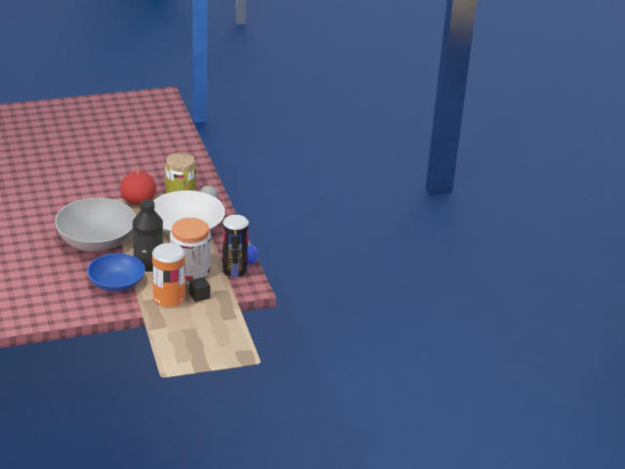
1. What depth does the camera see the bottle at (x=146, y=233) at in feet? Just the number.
9
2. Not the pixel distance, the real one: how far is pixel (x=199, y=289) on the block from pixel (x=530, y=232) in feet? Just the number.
6
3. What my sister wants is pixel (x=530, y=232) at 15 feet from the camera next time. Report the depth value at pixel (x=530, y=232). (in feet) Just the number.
14
